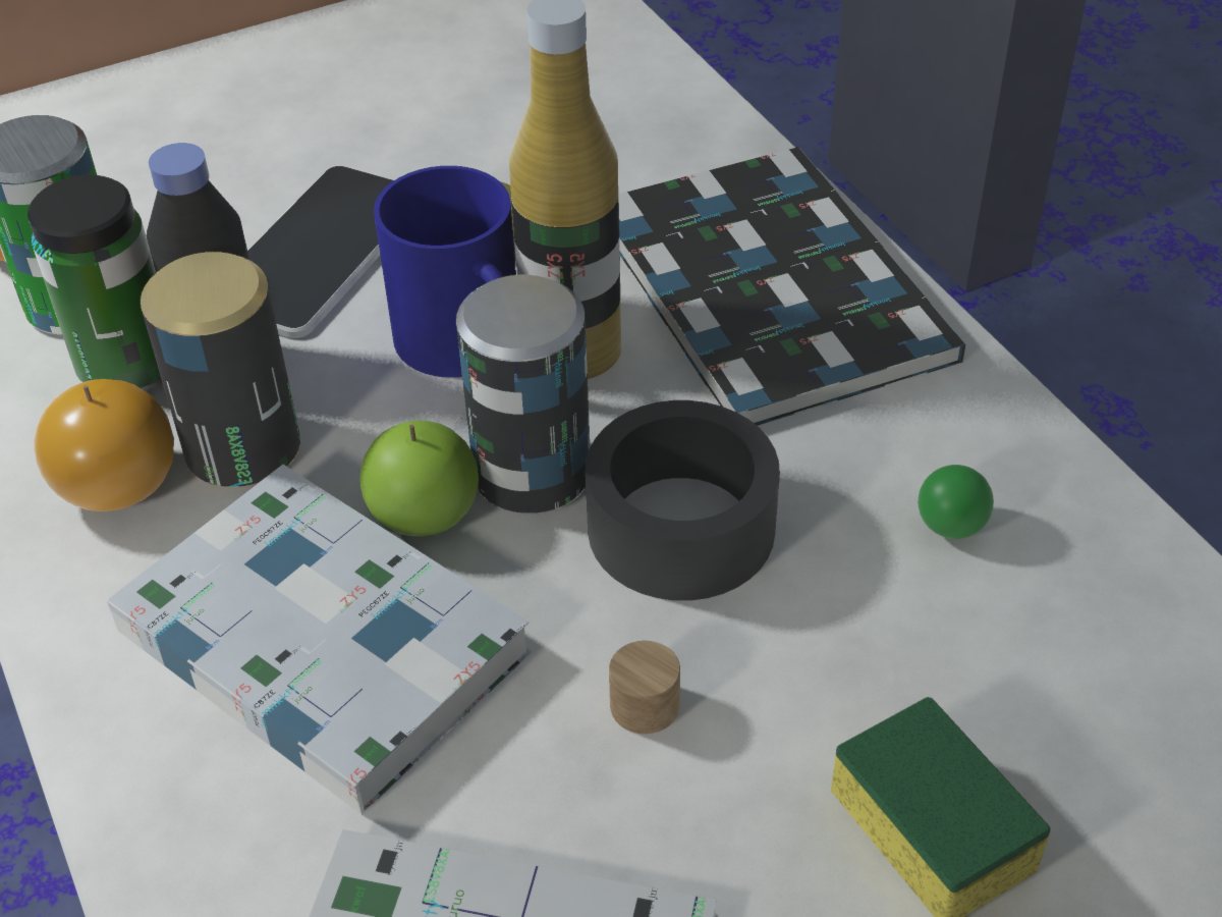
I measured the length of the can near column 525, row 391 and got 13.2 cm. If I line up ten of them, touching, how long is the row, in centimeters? 132
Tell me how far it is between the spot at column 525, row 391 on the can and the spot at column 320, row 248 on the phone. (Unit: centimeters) 28.7
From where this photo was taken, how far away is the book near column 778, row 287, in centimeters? 102.9
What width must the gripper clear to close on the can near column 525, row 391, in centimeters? 6.4
